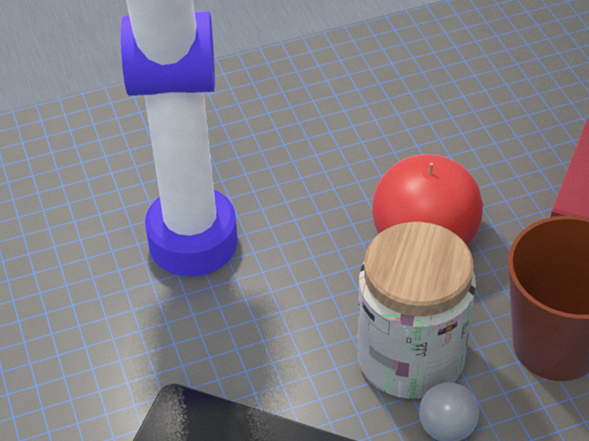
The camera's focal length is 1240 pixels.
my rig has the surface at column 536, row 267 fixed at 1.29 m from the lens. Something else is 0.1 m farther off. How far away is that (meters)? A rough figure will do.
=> 1.39 m
